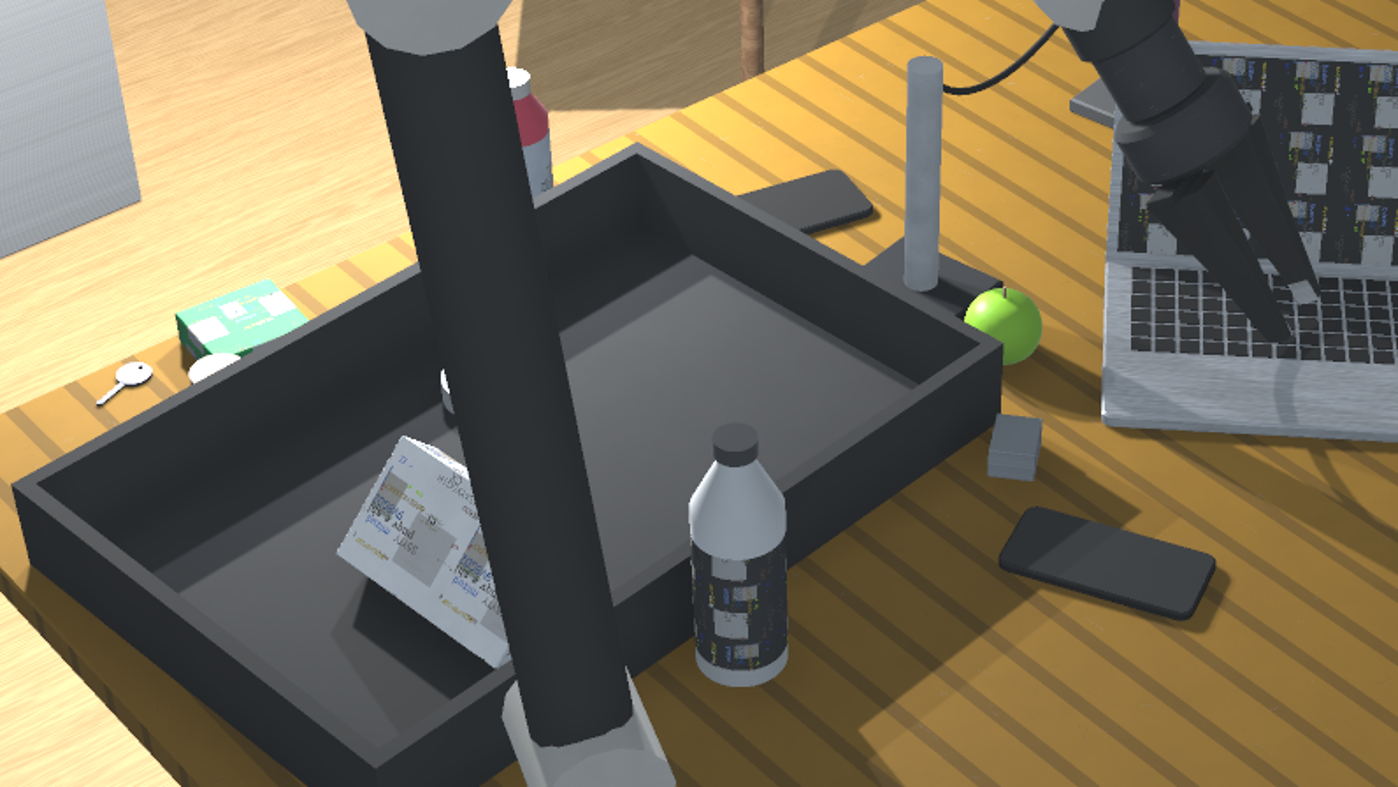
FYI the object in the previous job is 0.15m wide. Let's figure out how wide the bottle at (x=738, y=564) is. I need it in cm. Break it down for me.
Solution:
Depth ≈ 183.9 cm
Edges: (692, 557), (785, 553)
Size in pixels = √((785 - 692)² + (557 - 553)²) = 93 px
Focal length ≈ 2780 px
Real size = depth · size in pixels / focal length = 183.9 · 93 / 2780 = 6.2 cm
